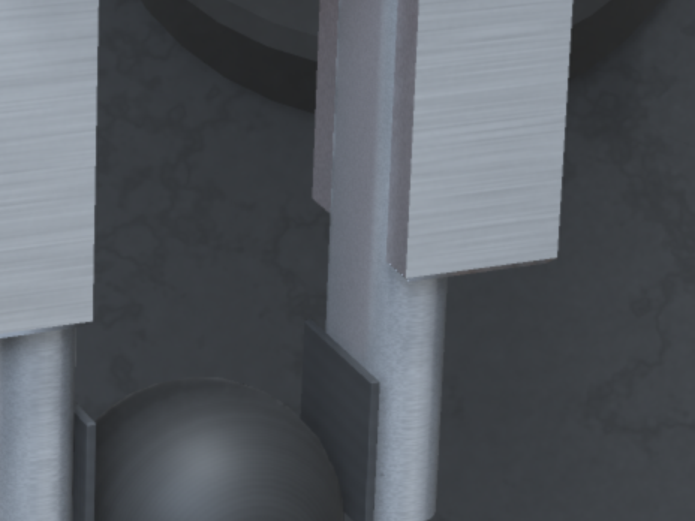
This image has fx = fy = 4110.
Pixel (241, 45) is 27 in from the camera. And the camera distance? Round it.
27 in
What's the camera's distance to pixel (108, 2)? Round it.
~28 in
